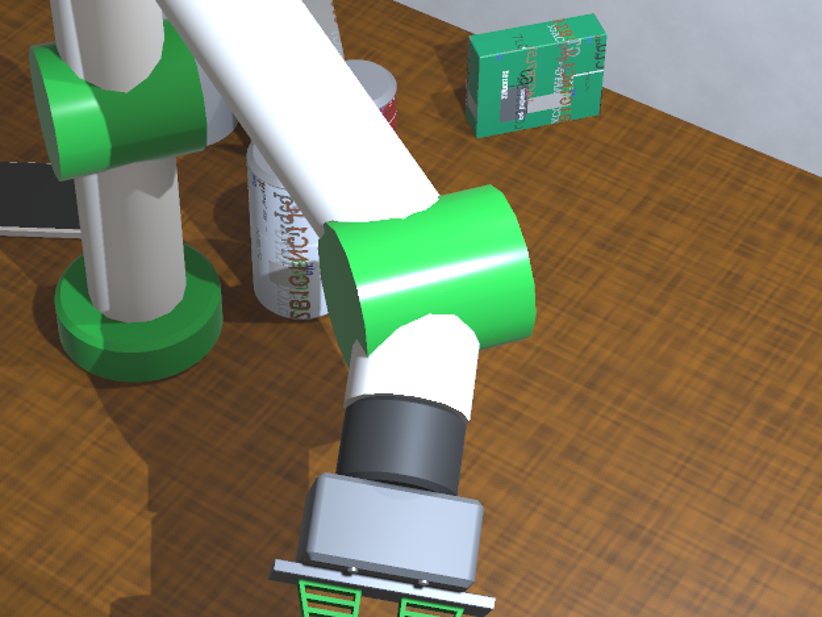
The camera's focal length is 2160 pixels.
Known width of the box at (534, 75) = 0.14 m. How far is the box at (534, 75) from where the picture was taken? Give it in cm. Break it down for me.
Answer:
Actual size: about 14.0 cm (your figure)
Edges: (466, 88), (604, 63)
Size in the image = sqrt((604 - 466)^2 + (88 - 63)^2) = 140 px
Distance from the camera = focal length * actual size / size in the image = 2160 * 14.0 / 140 = 216.0 cm
